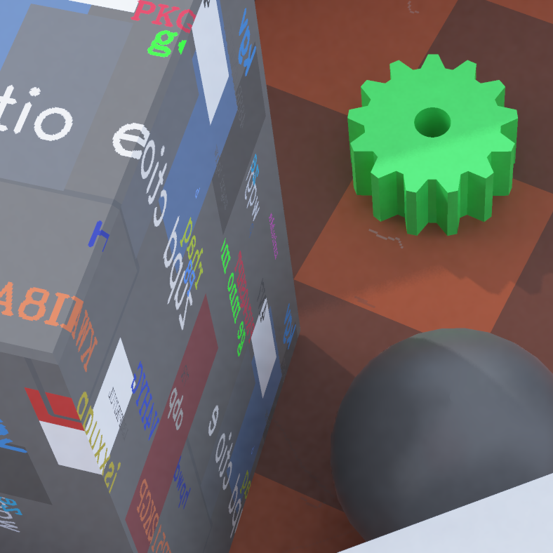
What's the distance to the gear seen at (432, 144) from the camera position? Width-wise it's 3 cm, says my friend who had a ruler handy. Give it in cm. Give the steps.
Real span: about 3.0 cm (as stated)
Endpoints: (349, 144), (516, 144)
Span in pixels = 516 - 349 = 167 px
Focal length: about 1760 px
Distance = focal length * real span / span in pixels = 1760 * 3.0 / 167 = 31.6 cm
